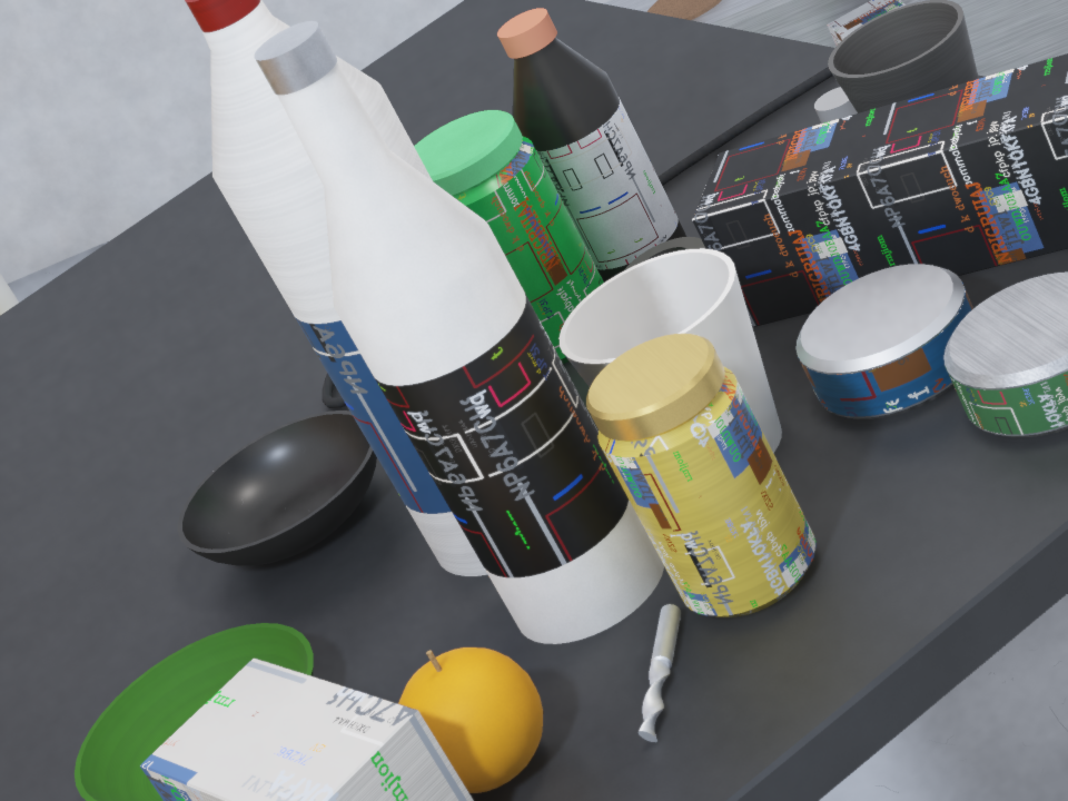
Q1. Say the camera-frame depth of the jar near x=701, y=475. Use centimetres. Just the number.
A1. 104.5

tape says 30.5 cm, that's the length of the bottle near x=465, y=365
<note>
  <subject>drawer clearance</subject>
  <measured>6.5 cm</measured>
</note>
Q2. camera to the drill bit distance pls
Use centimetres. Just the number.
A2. 107

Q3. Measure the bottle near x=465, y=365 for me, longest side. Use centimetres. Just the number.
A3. 30.5

